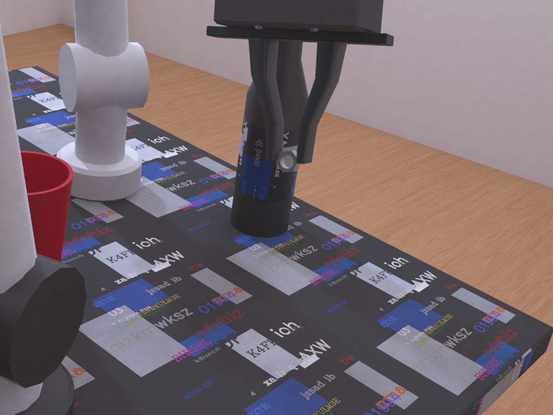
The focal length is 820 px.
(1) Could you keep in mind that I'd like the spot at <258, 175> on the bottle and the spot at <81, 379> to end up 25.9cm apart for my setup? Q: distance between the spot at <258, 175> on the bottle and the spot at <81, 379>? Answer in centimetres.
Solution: Measured point to point, the spot at <258, 175> on the bottle and the spot at <81, 379> are 27.5cm apart.
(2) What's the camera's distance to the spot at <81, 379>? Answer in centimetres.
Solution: The z-distance from the camera to the spot at <81, 379> is 59.3cm.
